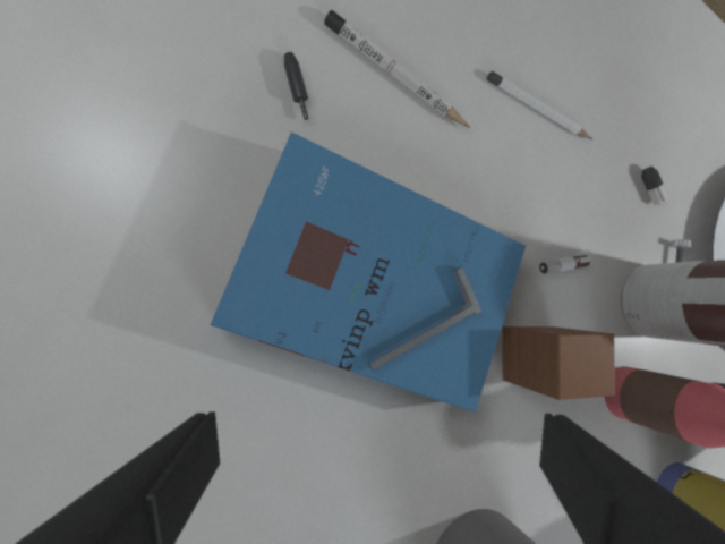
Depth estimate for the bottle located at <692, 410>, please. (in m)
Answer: 0.269
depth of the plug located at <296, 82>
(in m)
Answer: 0.264
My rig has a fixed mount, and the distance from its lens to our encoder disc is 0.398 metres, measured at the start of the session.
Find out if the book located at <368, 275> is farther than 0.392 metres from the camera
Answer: No.
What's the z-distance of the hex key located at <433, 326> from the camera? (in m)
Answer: 0.253
